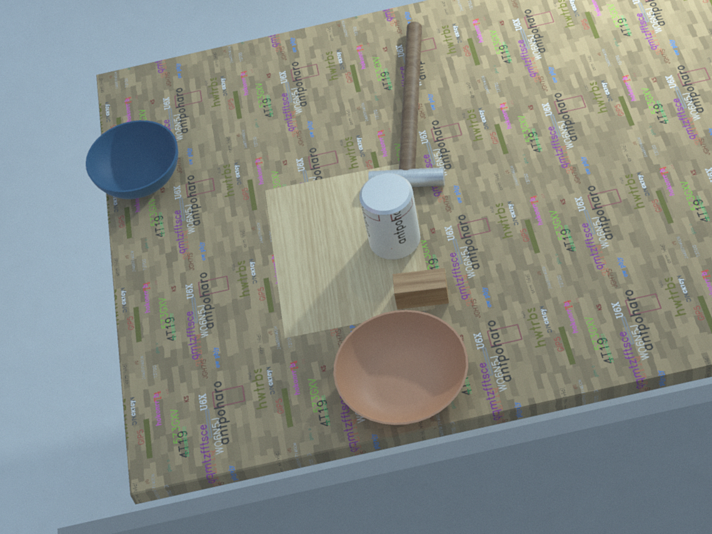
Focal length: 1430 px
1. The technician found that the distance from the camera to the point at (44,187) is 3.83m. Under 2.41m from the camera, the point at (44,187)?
No
